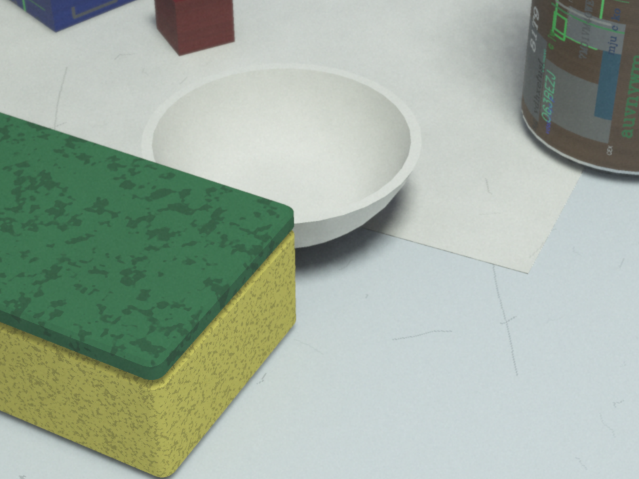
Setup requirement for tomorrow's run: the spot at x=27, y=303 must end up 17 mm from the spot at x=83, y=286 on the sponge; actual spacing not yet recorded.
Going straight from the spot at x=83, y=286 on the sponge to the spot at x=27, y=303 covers 14 mm.
